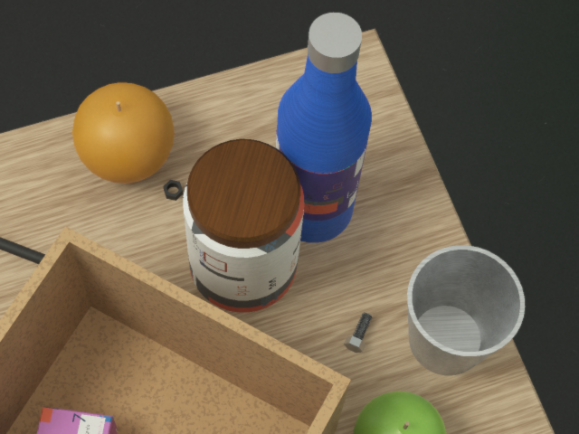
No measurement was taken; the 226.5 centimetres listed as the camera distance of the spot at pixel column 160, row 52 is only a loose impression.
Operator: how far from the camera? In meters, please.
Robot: about 1.887 m
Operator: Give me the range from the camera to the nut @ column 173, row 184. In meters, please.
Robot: about 0.882 m
